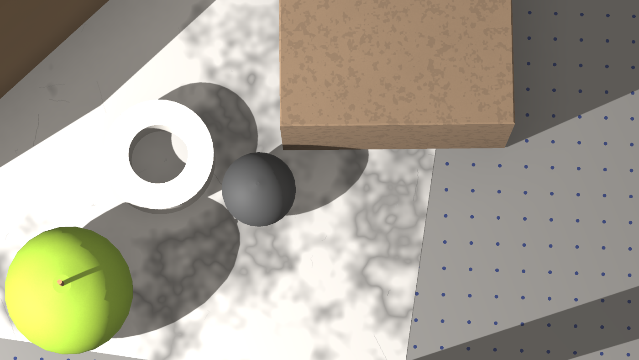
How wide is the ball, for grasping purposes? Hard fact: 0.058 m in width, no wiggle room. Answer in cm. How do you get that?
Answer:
Real size ≈ 5.8 cm, as given
There's nothing to calculate: the width is 5.8 cm.
